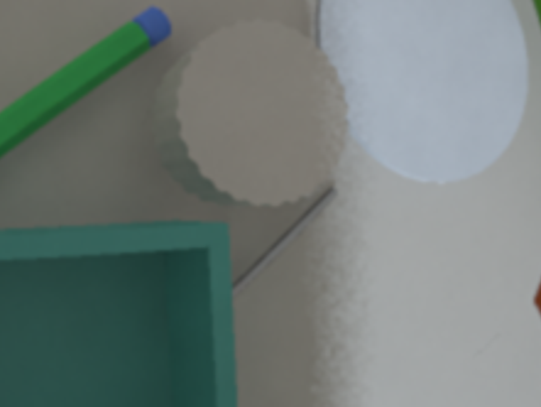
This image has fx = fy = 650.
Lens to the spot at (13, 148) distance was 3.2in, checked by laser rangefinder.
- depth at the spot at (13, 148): 3.2in
